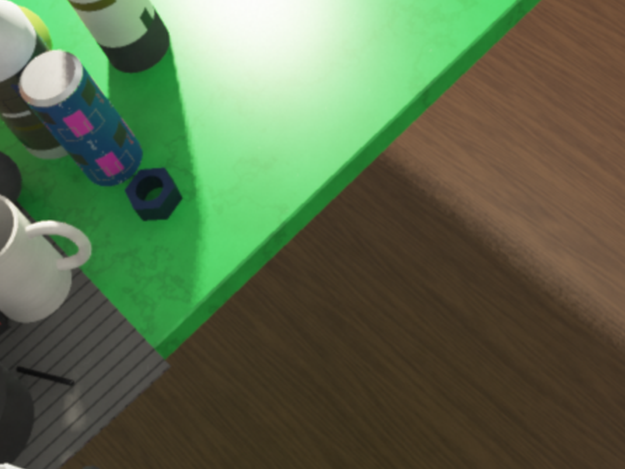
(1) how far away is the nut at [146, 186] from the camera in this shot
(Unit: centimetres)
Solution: The distance between the lens and the nut at [146, 186] is 117.9 cm.
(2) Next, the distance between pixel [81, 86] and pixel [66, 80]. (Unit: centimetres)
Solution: The direct distance between pixel [81, 86] and pixel [66, 80] works out to 1.3 cm.
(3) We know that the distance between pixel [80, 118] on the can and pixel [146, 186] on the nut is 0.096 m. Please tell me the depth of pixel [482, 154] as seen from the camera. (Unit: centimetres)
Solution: The distance between the lens and pixel [482, 154] is 208.5 cm.
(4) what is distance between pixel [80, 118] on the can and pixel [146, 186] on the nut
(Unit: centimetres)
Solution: The direct distance between pixel [80, 118] on the can and pixel [146, 186] on the nut works out to 9.6 cm.
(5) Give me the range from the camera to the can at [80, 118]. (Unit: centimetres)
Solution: The distance from the camera to the can at [80, 118] is 111.1 cm.
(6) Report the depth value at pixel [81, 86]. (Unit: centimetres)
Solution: The range from the camera to pixel [81, 86] is 109.5 cm.
